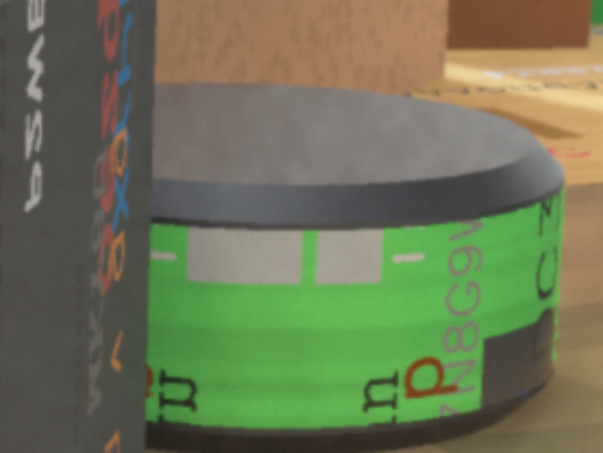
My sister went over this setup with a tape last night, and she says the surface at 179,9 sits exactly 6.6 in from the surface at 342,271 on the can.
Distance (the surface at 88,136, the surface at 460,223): 2.7 in
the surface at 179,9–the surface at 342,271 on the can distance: 6.6 in
